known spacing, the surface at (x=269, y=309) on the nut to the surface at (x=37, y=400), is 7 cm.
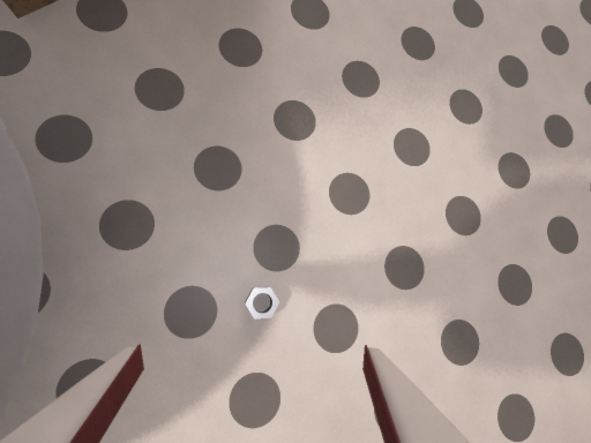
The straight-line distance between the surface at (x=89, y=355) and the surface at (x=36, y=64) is 10 cm.
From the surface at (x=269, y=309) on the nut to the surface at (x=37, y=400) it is 7 cm.
